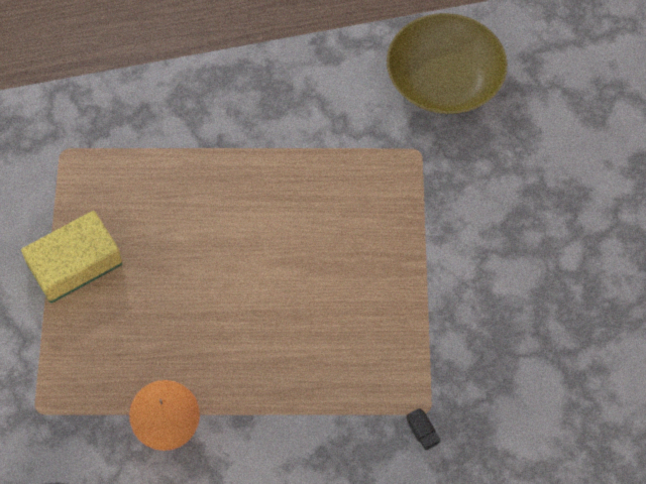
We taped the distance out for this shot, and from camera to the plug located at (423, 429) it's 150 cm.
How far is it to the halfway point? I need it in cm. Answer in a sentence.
Going by the figure you gave, it's 75 cm.
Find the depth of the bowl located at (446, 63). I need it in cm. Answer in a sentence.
The bowl located at (446, 63) has a depth from the camera of 173 cm.
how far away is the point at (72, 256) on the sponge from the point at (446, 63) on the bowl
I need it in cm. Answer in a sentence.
From the point at (446, 63) on the bowl to the point at (72, 256) on the sponge it is 51 cm.
